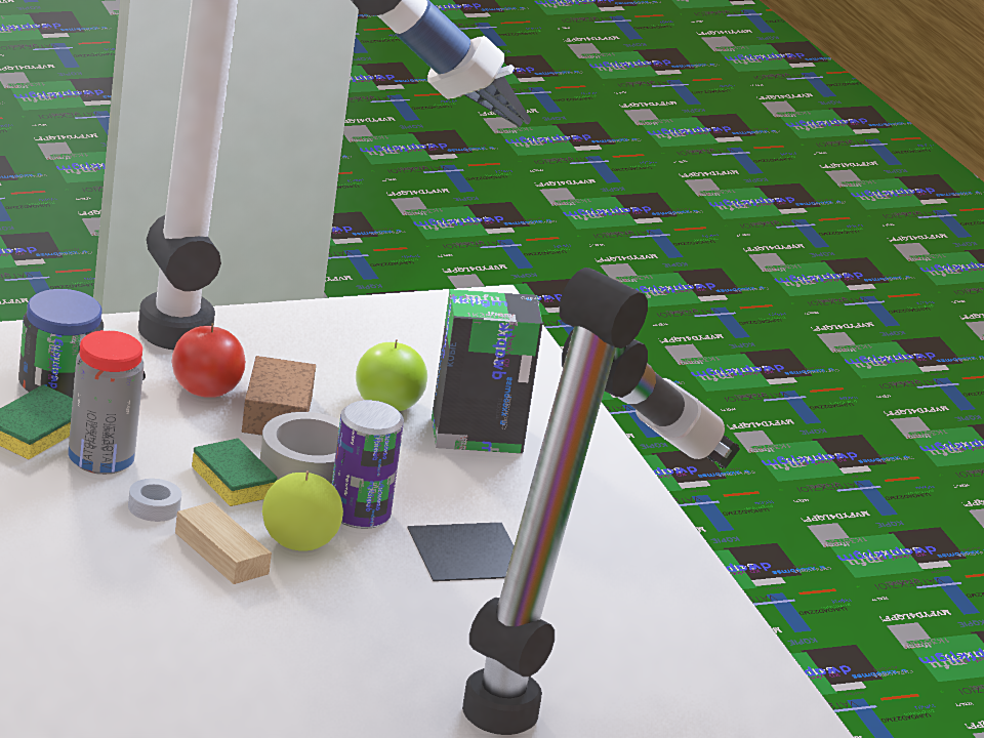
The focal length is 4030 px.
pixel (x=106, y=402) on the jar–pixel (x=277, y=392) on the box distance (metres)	0.24
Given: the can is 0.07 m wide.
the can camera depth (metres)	4.5
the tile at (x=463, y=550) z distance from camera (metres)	4.52
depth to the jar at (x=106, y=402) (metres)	4.53
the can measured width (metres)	0.07
